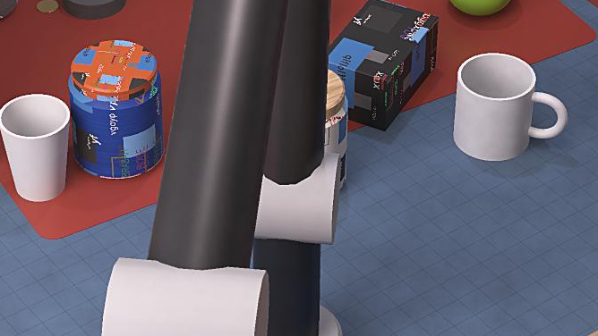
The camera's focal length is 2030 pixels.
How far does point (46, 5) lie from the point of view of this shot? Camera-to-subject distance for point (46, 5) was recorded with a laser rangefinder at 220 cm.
220 cm
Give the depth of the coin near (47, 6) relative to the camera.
219.9 cm
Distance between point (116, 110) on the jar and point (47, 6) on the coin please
32.2 cm
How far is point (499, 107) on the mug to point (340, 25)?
27.8 cm
